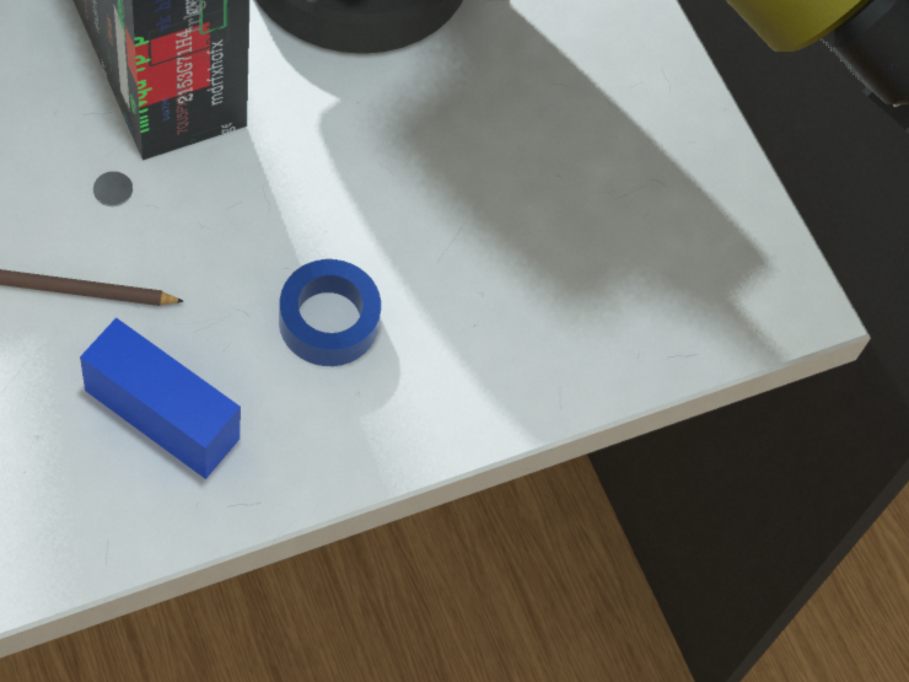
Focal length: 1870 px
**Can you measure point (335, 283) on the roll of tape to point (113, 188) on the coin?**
128 millimeters

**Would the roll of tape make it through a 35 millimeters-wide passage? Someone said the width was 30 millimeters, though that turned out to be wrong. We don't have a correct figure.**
nope

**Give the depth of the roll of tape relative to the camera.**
939 millimeters

